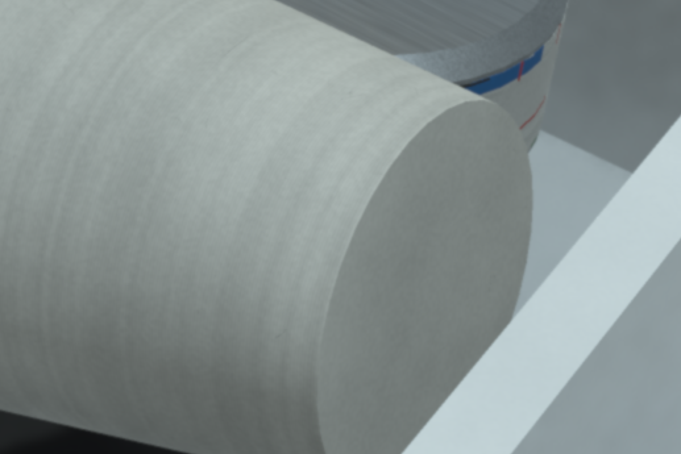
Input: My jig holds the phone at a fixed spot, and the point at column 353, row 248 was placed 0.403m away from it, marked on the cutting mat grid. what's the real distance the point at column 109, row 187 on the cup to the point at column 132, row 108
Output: 0.012m.
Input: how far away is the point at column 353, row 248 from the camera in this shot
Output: 0.403m.
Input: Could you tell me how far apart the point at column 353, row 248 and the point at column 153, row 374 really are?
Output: 0.037m.
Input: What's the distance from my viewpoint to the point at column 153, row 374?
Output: 0.418m.
